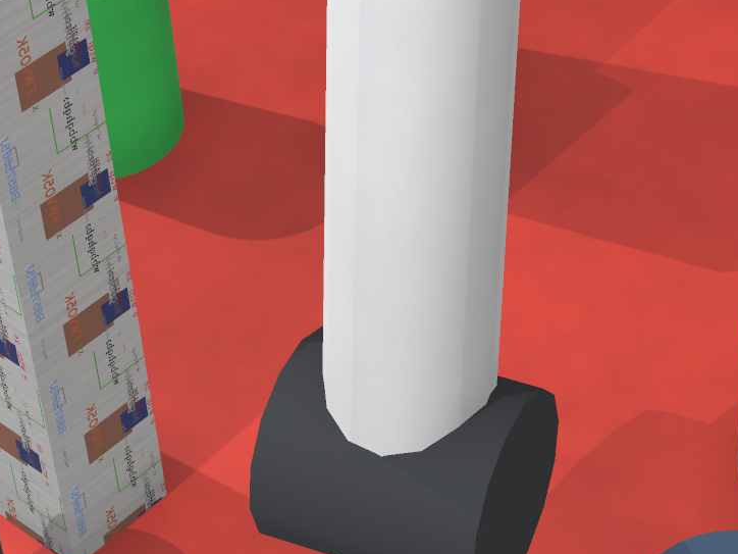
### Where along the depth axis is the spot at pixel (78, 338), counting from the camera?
Approx. 95.2 cm

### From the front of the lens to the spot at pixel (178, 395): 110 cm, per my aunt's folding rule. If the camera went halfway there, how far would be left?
55 cm

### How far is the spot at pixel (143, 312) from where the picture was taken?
Approx. 114.1 cm

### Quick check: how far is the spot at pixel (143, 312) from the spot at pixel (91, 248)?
Approx. 20 cm

